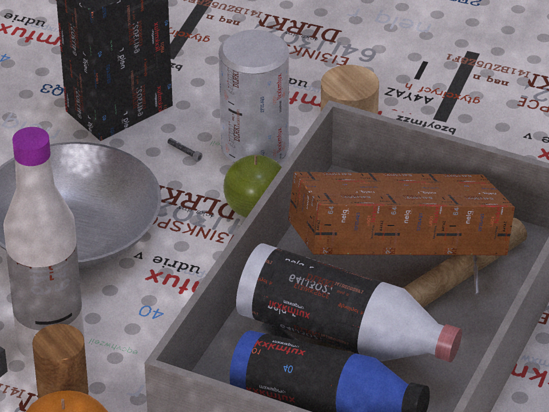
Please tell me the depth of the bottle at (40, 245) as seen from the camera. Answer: 1.86 metres
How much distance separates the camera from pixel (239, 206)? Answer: 2.06 metres
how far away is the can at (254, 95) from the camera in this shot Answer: 2.08 metres
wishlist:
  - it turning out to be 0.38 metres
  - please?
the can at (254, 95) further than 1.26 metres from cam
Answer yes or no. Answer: Yes
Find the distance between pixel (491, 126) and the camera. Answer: 2.19 metres
